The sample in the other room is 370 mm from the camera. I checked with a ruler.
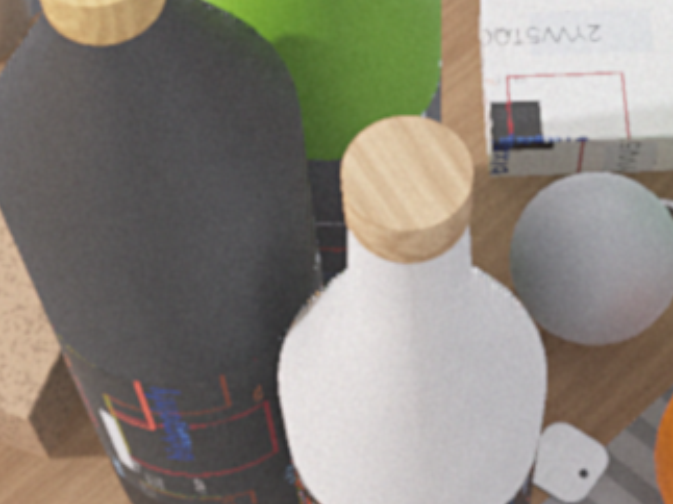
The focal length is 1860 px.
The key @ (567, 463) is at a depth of 706 mm.
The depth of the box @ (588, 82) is 754 mm.
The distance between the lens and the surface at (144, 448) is 619 mm.
